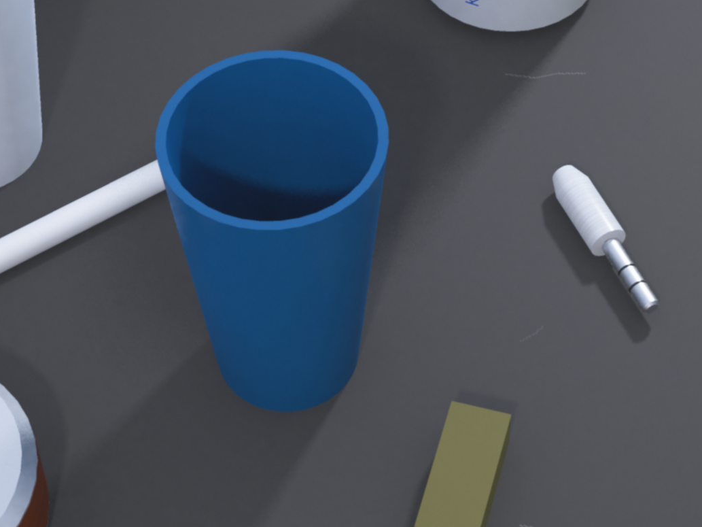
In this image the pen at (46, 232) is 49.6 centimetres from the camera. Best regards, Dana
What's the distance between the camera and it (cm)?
49.6 centimetres.
